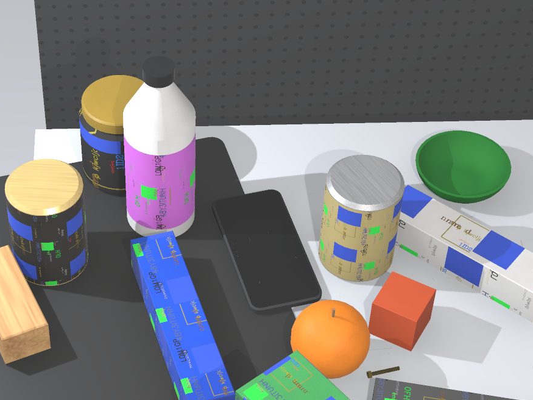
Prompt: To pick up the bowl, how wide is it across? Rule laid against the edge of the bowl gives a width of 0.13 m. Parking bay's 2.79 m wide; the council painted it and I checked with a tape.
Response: 0.13 m.

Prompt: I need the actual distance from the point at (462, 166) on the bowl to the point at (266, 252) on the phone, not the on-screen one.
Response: 0.33 m.

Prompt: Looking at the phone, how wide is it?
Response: 0.1 m.

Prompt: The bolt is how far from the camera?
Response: 1.86 m.

